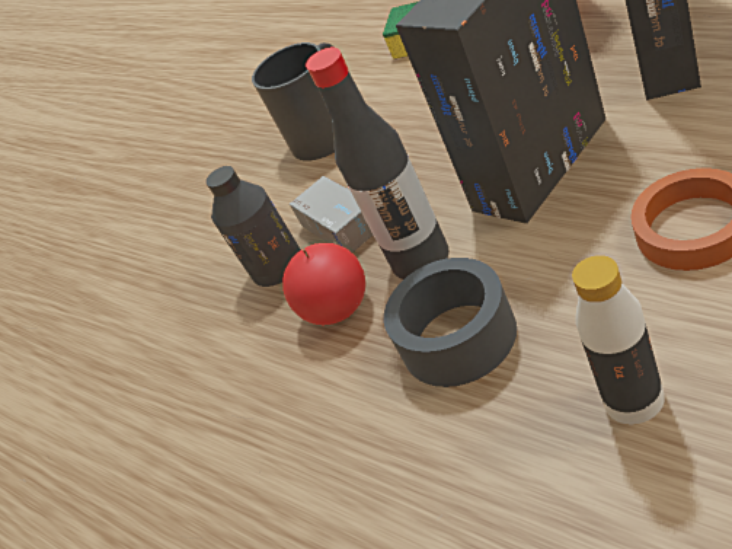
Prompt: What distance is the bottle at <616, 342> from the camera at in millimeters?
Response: 604

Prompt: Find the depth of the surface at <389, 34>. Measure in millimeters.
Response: 1143

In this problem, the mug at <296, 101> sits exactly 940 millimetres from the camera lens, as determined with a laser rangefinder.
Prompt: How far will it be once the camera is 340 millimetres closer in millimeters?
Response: 600

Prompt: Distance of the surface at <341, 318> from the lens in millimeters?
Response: 774

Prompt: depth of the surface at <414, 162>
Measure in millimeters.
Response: 919

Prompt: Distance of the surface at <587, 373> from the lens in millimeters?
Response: 656

